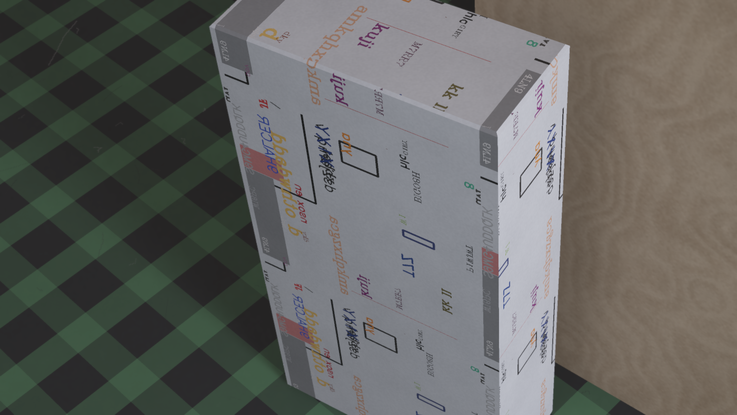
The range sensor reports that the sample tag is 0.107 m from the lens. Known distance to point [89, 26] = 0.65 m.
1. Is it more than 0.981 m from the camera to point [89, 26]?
no
